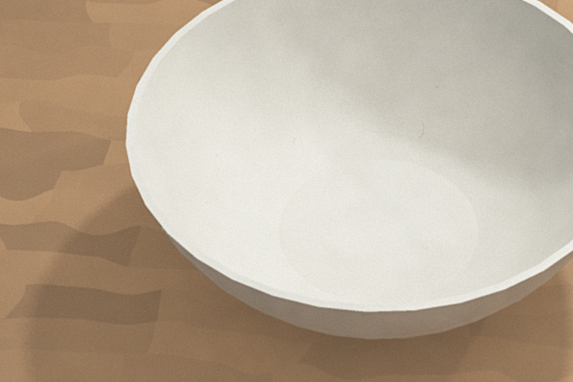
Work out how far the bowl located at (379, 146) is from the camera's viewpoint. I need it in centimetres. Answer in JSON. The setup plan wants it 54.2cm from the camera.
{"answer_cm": 80.8}
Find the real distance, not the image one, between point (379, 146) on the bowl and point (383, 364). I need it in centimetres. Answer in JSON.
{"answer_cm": 10.5}
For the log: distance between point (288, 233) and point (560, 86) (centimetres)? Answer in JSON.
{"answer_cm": 11.4}
